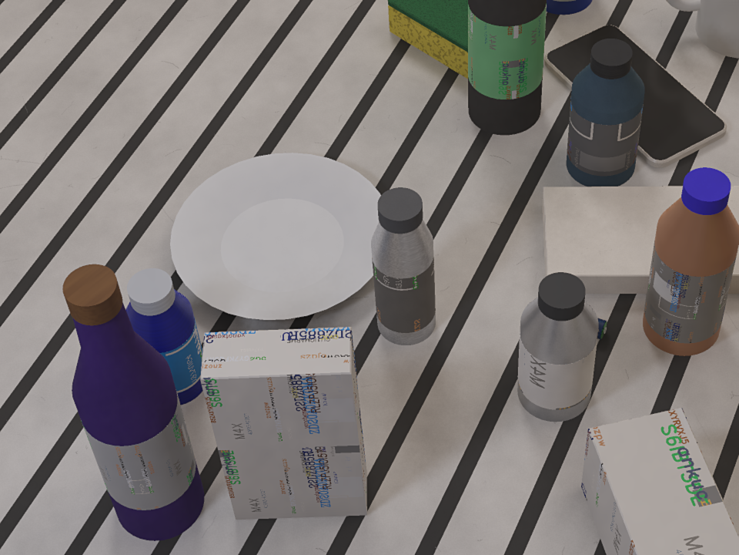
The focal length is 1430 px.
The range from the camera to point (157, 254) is 1104 mm.
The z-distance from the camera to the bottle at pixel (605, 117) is 1062 mm.
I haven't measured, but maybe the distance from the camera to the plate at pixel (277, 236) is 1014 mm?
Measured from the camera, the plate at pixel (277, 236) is 1104 mm away.
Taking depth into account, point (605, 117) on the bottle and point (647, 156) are 86 mm apart.
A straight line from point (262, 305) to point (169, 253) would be 101 mm long.
